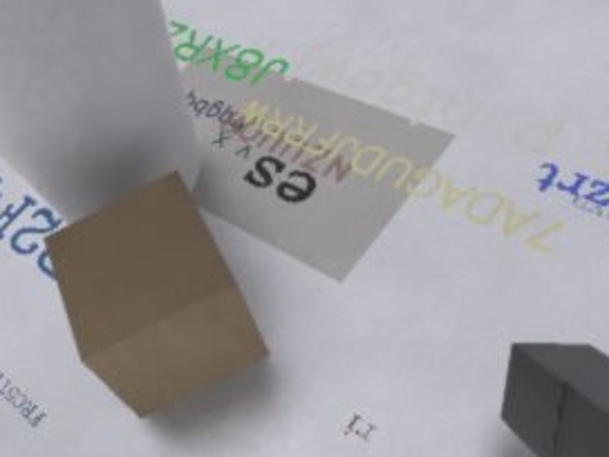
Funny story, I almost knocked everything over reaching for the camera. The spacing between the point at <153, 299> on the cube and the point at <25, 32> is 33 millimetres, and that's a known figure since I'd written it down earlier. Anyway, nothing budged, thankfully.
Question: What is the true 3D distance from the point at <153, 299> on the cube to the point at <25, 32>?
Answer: 33 millimetres

